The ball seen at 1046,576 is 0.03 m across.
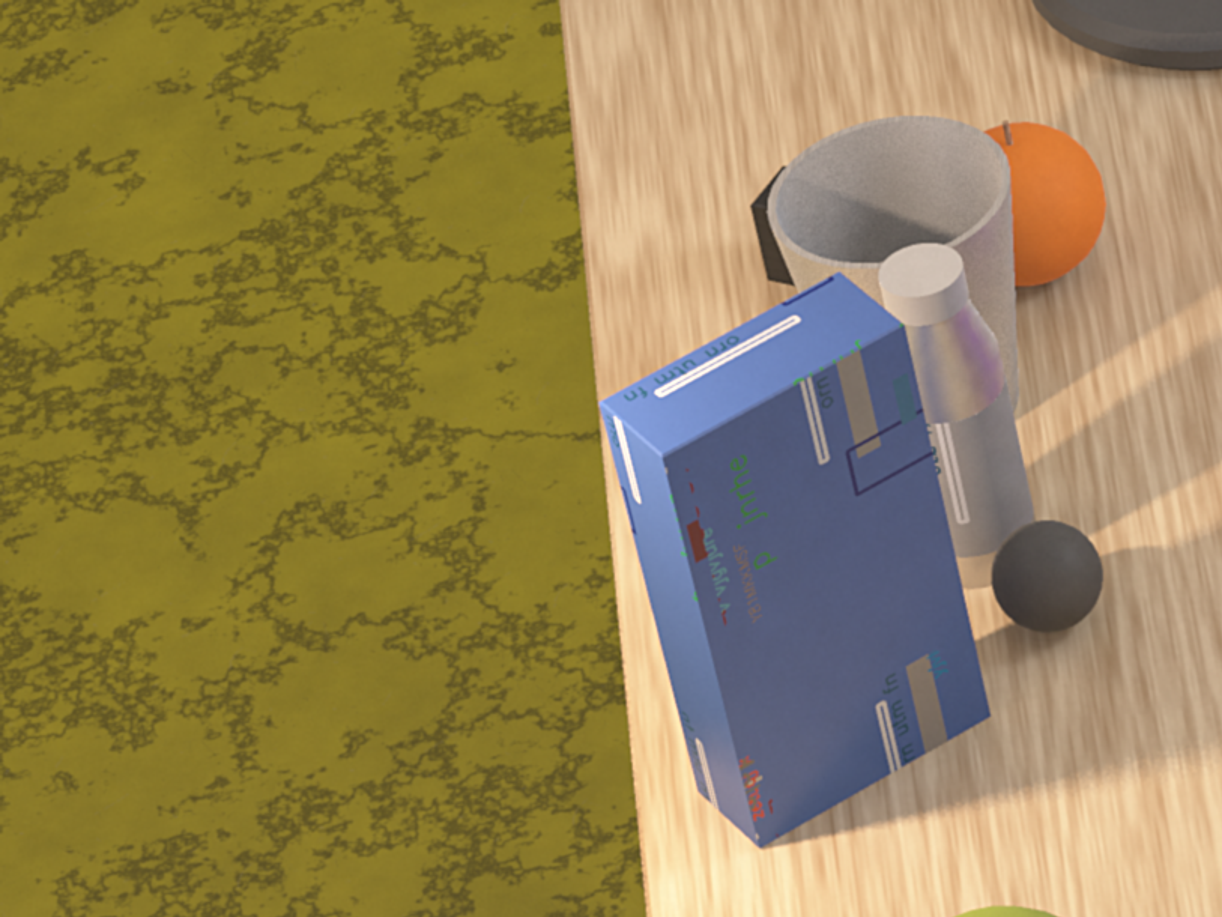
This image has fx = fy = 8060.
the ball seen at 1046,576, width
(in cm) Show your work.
Physical size ≈ 3.0 cm (given)
No estimate is needed, so the answer is 3.0 cm.
